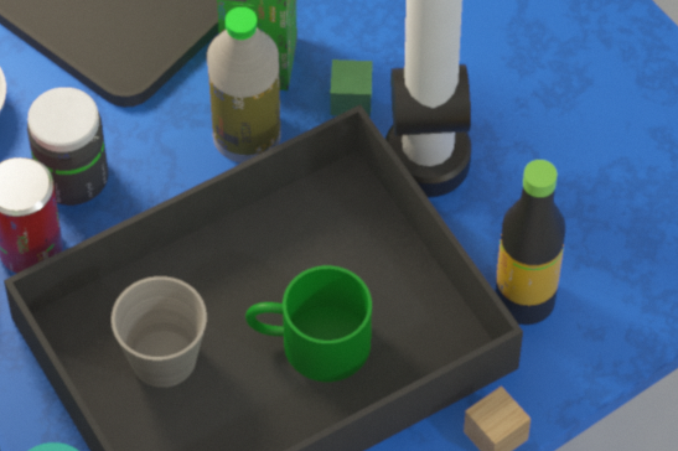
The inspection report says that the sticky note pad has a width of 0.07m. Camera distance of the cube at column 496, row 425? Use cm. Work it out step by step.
Actual size ≈ 5.5 cm
Edges: (475, 443), (518, 406)
Size in the image = sqrt((518 - 475)^2 + (443 - 406)^2) = 57 px
Focal length ≈ 2640 px
Depth = focal length * actual size / size in the image = 2640 * 5.5 / 57 = 254.7 cm
